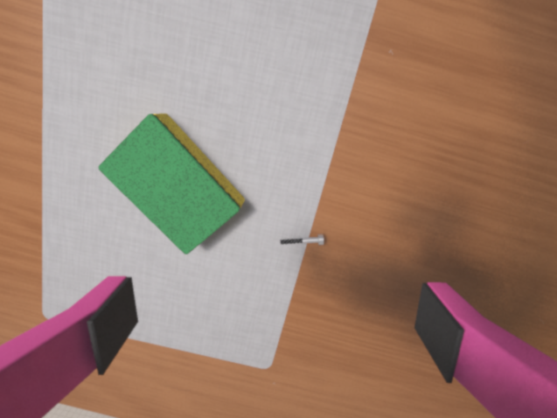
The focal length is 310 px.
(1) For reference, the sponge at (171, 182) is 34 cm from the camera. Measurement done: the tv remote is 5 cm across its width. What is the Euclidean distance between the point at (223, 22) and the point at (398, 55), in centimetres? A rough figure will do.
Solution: 19
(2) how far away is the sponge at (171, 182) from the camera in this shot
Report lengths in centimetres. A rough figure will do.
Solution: 34
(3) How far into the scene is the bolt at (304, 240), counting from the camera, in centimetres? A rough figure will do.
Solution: 39
